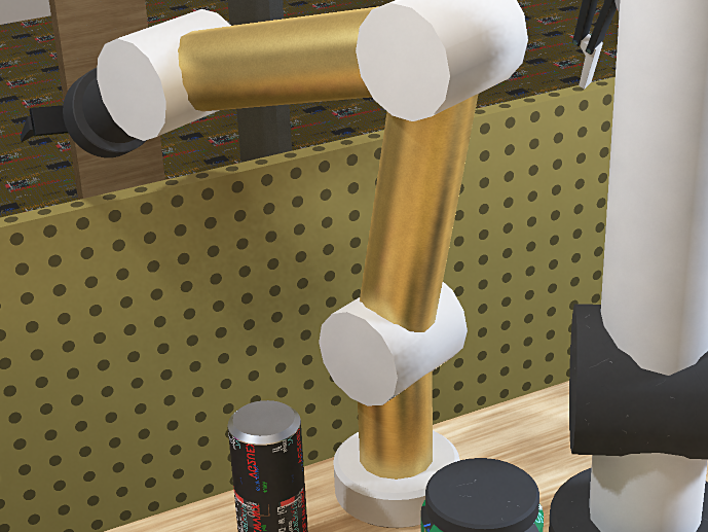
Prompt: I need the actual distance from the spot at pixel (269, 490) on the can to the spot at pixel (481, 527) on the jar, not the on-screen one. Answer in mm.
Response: 174 millimetres

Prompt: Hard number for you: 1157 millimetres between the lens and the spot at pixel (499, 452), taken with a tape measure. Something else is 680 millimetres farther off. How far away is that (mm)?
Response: 1837 millimetres

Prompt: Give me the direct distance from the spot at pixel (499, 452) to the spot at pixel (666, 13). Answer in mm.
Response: 475 millimetres

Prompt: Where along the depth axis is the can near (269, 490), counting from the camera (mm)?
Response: 977 millimetres

